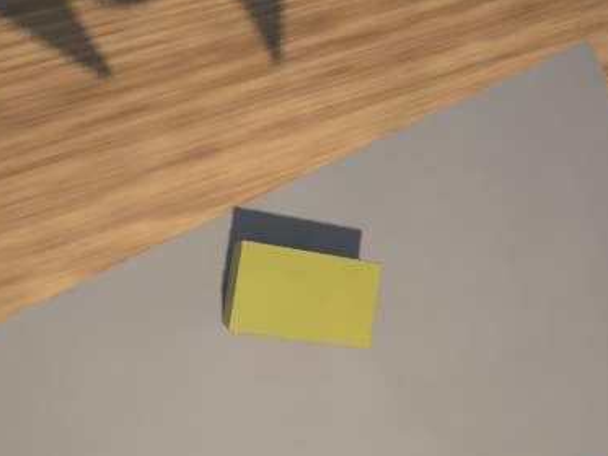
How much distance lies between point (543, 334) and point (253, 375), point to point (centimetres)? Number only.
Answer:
23.8
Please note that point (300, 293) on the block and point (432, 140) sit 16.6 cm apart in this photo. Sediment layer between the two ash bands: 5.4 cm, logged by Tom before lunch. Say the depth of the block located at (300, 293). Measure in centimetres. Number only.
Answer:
32.5
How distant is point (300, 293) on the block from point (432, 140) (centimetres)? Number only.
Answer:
16.6
